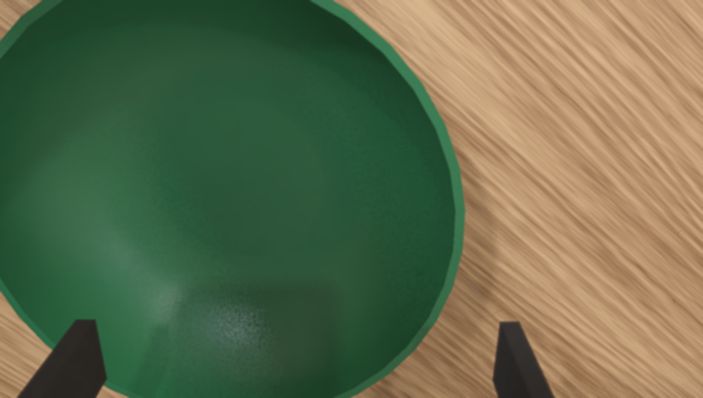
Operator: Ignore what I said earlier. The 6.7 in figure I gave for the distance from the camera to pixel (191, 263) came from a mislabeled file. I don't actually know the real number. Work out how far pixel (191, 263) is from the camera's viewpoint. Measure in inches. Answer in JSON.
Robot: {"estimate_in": 9.2}
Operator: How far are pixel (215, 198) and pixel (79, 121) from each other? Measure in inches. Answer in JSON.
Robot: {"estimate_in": 2.1}
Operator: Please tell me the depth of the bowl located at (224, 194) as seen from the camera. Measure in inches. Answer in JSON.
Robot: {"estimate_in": 8.7}
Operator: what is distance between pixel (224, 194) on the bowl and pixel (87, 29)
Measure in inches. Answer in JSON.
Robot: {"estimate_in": 2.9}
